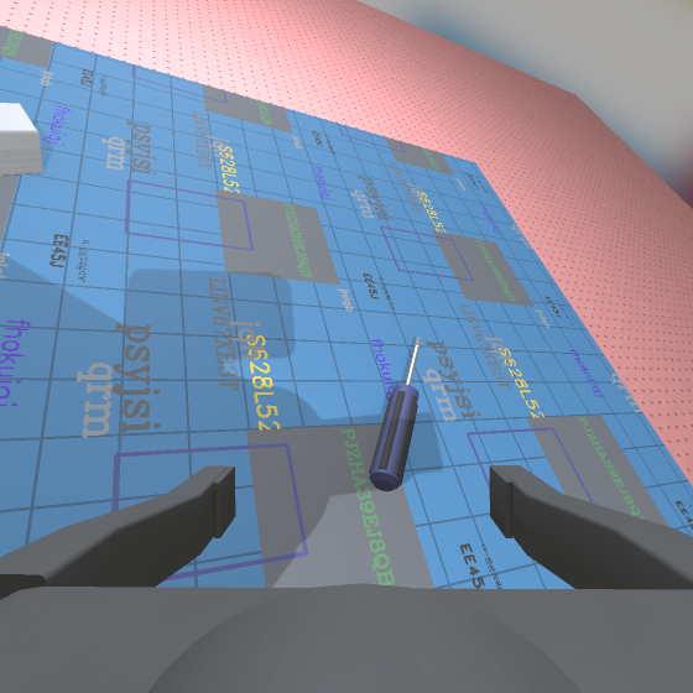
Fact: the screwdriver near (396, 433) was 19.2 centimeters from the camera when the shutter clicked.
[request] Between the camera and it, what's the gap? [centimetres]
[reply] 19.2 centimeters
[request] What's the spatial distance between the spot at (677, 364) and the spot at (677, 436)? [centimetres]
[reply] approx. 39.2 centimeters
